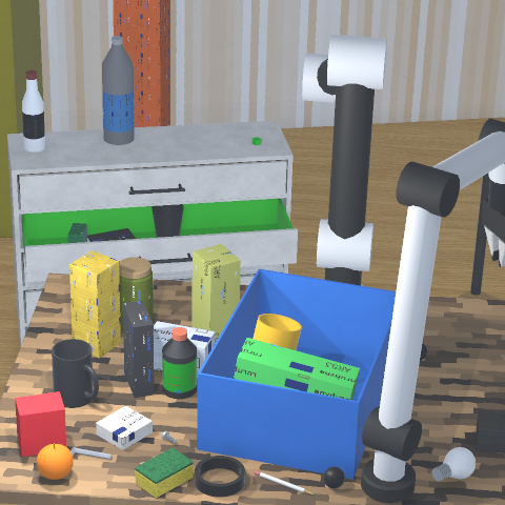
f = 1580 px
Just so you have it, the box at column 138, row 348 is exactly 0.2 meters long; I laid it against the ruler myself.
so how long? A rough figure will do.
0.2 meters
